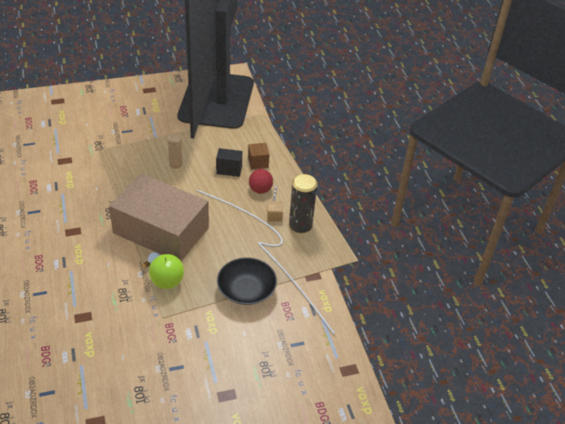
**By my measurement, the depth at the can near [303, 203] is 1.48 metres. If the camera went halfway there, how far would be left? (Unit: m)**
0.74 metres.

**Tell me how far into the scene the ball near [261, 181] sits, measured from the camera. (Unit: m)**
Around 1.58 metres.

